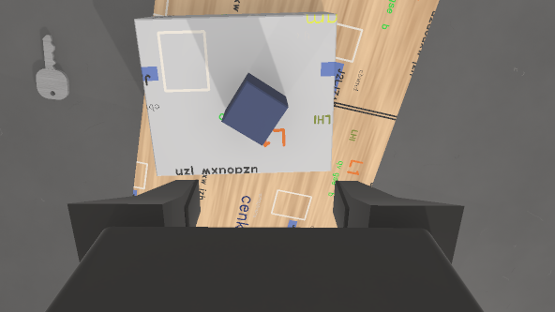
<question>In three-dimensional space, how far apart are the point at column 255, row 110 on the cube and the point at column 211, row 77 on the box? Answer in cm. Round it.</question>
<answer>4cm</answer>
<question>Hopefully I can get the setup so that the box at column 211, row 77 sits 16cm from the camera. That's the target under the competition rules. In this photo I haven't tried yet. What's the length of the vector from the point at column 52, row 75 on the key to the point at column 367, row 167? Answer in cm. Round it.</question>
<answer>27cm</answer>
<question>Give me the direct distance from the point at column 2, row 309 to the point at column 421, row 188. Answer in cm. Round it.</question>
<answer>44cm</answer>
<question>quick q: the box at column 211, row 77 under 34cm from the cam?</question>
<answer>yes</answer>
